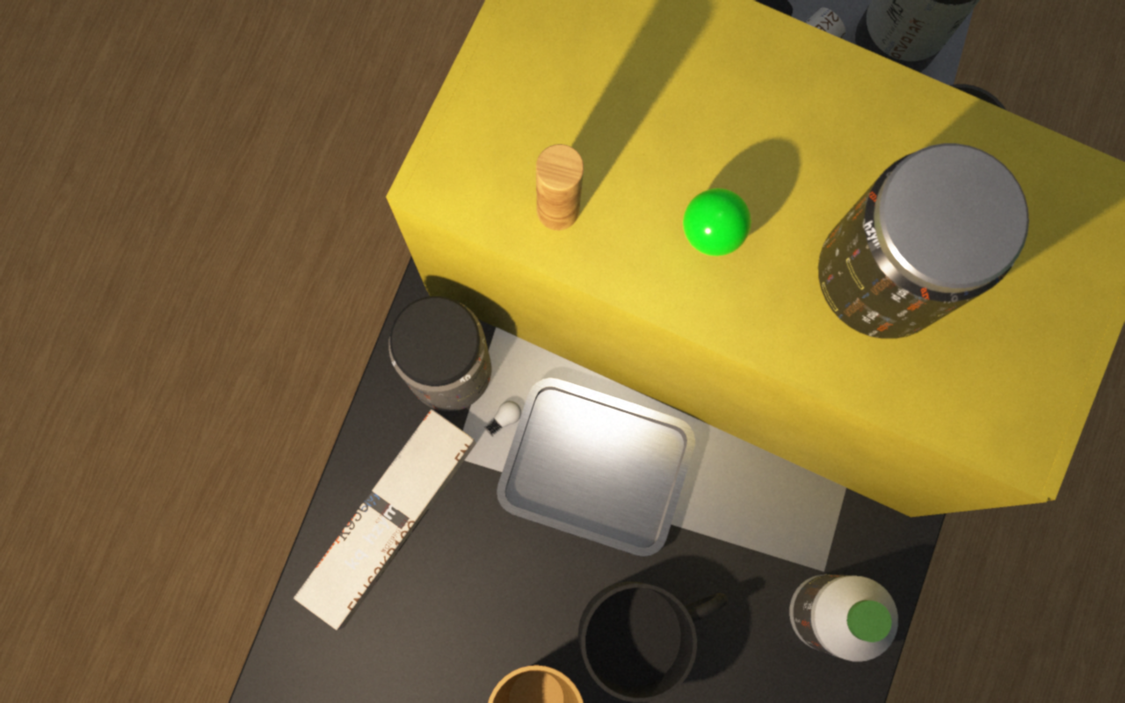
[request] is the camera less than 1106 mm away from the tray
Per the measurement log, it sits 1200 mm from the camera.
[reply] no
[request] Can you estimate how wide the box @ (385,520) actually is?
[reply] 53 mm
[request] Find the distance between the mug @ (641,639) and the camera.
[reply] 1172 mm
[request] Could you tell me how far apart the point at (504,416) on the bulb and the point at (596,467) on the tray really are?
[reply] 103 mm
